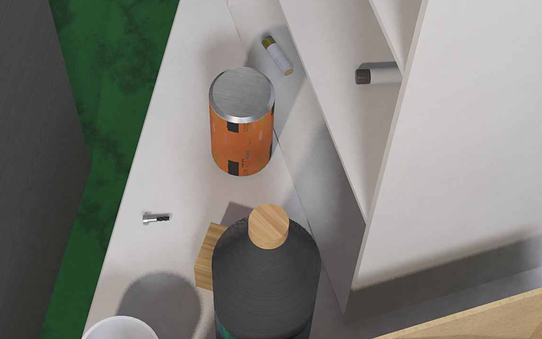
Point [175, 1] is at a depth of 2376 millimeters.
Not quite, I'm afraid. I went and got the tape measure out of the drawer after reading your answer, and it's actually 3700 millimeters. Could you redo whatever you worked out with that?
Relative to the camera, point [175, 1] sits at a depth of 3700 millimeters.
